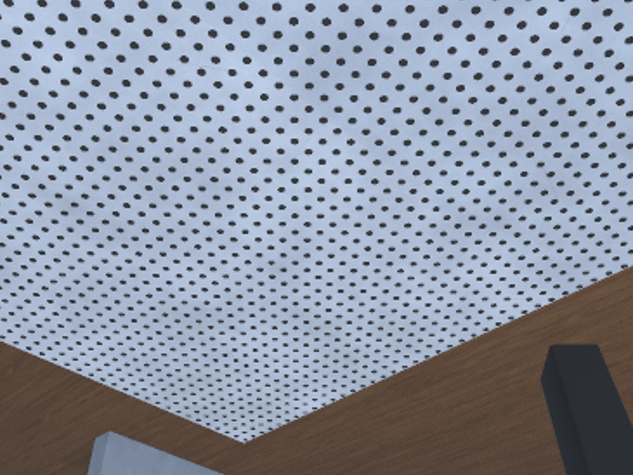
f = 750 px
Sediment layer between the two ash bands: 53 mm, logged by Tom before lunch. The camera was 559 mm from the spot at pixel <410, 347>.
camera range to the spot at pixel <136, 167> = 414 mm
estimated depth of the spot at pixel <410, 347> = 559 mm
